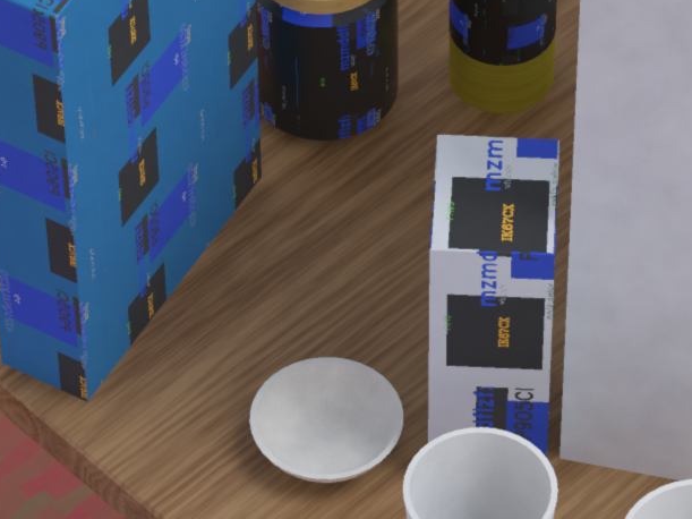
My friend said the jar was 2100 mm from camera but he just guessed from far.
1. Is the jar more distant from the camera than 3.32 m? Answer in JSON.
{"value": false}
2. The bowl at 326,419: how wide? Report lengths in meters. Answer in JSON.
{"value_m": 0.08}
